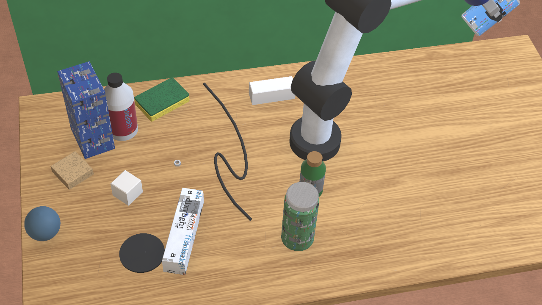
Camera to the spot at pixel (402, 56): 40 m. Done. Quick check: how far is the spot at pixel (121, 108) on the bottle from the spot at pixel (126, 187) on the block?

About 0.17 m.

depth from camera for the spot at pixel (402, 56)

About 1.92 m, going by the photo. Is 40 m a typo?

